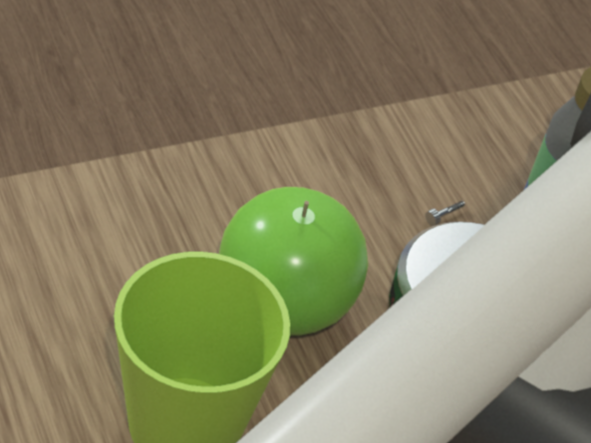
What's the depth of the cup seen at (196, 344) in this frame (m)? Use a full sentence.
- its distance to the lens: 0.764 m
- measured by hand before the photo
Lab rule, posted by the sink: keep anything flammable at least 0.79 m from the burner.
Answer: Measured from the camera, the cup seen at (196, 344) is 0.764 m away.
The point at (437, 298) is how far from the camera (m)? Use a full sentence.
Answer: Relative to the camera, the point at (437, 298) sits at a depth of 0.492 m.
